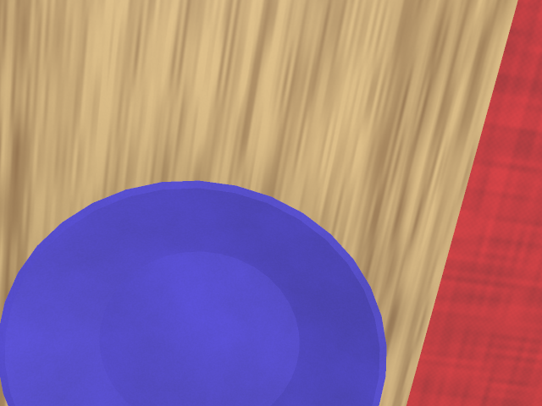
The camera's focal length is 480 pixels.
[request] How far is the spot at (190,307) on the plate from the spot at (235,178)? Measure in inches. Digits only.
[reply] 2.5
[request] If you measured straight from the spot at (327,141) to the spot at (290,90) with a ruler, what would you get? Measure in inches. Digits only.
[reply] 1.1
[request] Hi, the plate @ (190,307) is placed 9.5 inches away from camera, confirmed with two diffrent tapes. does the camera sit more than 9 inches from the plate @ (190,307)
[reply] Yes
